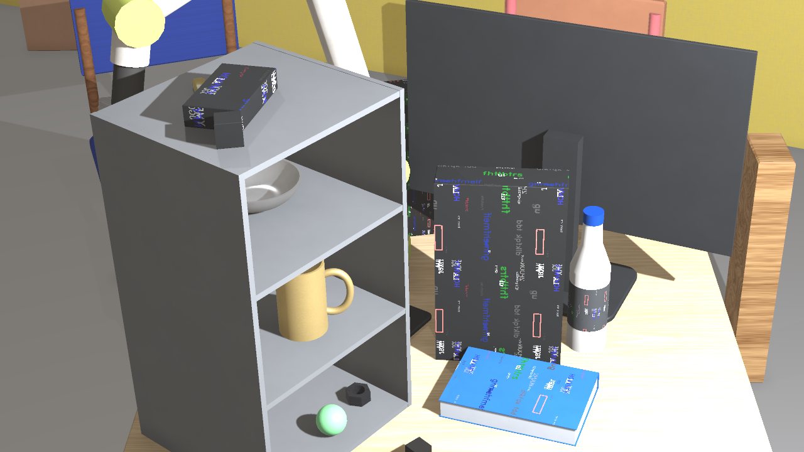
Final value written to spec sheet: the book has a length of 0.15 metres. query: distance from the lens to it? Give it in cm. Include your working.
Real size ~ 15.0 cm, as given
Opposite edges: (450, 379), (589, 410)
Apparent size = sqrt((589 - 450)**2 + (410 - 379)**2) = 142 px
Focal length ~ 1300 px
Depth = focal length * real size / apparent size = 1300 * 15.0 / 142 = 137.3 cm
